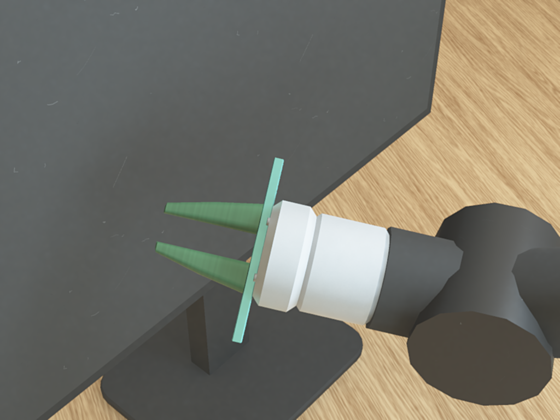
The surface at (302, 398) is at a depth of 912 millimeters.
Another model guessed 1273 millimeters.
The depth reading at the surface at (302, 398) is 912 millimeters.
